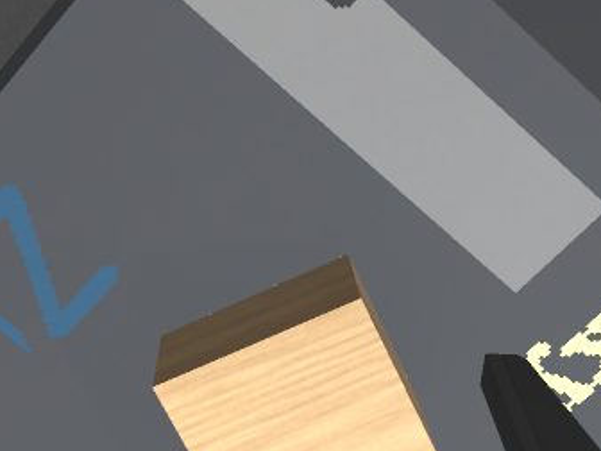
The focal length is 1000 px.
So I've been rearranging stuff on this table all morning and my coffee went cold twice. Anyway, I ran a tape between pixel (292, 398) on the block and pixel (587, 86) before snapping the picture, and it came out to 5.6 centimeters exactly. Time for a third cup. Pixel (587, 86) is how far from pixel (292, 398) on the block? 5.6 centimeters.
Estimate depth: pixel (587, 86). Approx. 13.7 centimeters.
